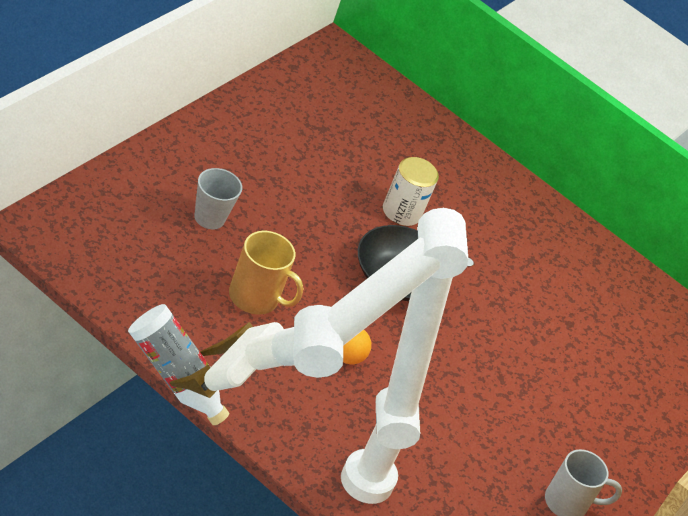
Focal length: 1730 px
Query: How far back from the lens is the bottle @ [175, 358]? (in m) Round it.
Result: 2.5 m
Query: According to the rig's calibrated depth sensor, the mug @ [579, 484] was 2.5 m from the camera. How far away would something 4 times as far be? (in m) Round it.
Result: 10 m
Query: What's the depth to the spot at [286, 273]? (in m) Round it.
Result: 2.6 m
